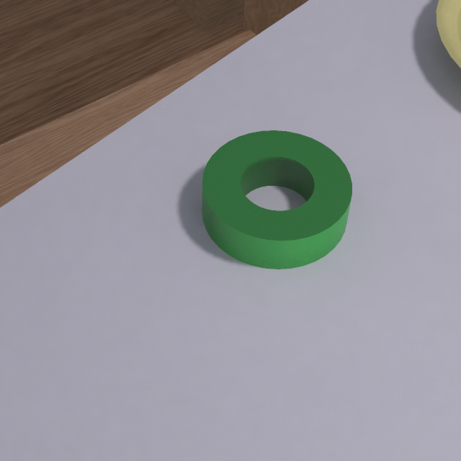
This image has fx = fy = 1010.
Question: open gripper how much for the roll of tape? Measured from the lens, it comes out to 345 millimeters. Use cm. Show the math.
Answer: Depth: about 34.5 cm (from the question)
Edges: (202, 199), (351, 199)
Apparent size = 351 - 202 = 149 px
Real size = depth * apparent size / focal length = 34.5 * 149 / 1010 = 5.1 cm
